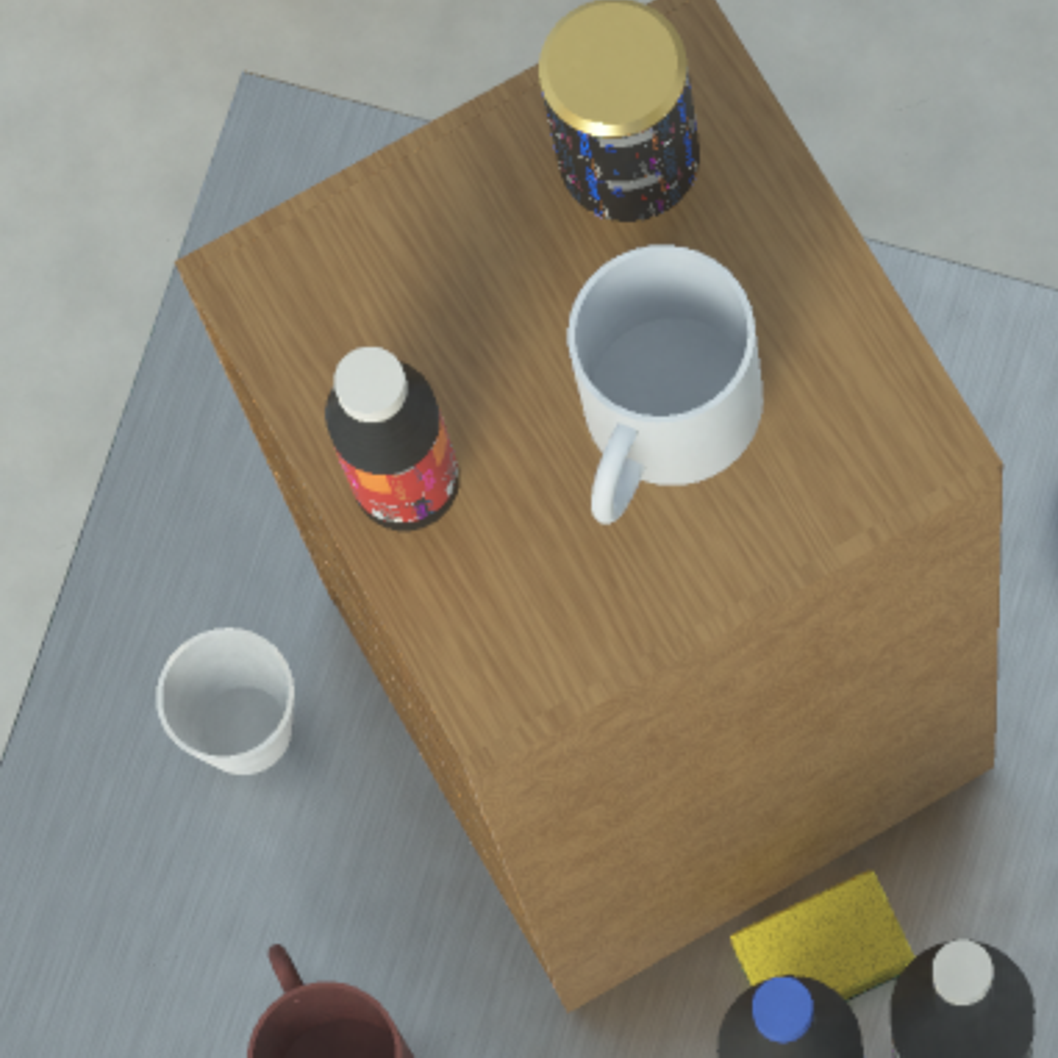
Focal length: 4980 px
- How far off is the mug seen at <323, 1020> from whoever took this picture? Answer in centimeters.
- About 278 centimeters from the camera.
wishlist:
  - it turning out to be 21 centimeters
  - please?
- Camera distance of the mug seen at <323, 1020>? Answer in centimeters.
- It's roughly 278 centimeters from the lens.
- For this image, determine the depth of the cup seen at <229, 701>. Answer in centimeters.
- Around 285 centimeters.
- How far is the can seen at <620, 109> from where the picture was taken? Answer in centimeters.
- Depth: 220 centimeters.
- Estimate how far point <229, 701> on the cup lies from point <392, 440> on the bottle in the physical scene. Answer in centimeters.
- About 72 centimeters, straight-line.
